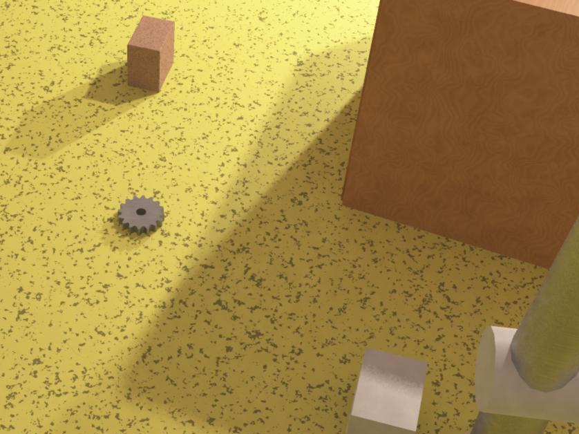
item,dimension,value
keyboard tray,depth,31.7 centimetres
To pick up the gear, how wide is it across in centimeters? 5 centimetres.
